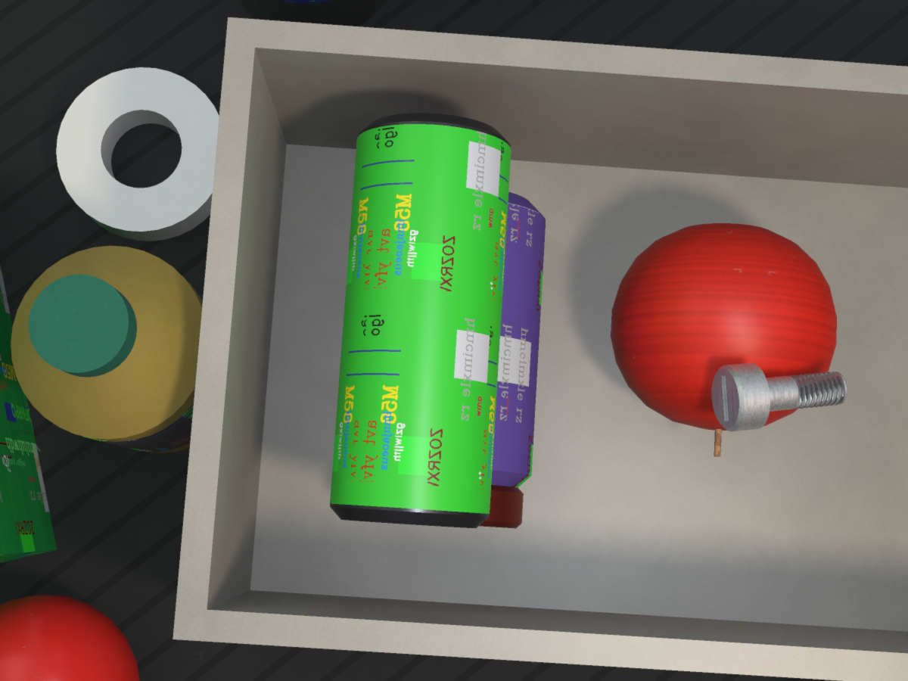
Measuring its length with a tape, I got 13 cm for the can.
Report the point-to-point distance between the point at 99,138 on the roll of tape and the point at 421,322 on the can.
18.1 cm

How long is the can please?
13 cm

